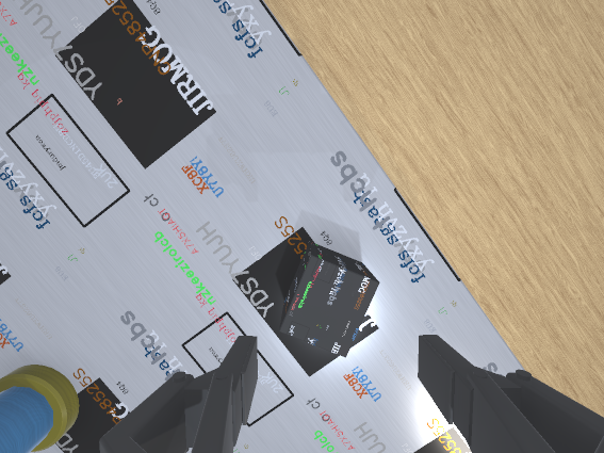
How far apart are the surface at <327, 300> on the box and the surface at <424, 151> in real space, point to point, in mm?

992 mm.

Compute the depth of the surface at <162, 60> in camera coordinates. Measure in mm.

293 mm.

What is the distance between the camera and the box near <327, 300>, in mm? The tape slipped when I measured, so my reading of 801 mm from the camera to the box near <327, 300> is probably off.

243 mm.

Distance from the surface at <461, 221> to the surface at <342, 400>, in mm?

971 mm.

